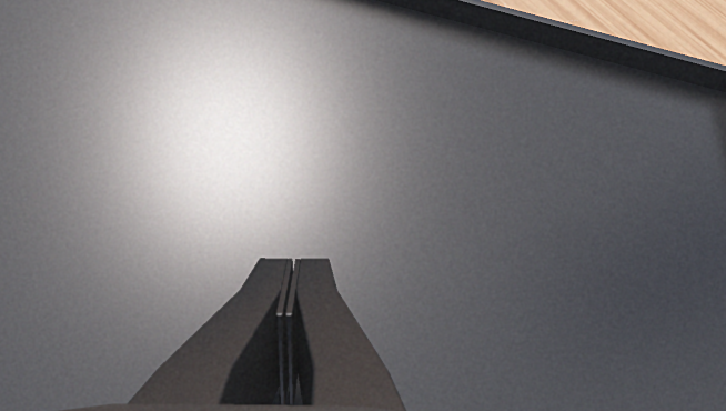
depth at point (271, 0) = 202 mm
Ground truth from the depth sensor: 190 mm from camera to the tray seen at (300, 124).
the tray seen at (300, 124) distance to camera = 190 mm
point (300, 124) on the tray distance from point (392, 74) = 46 mm
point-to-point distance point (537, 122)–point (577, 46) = 48 mm
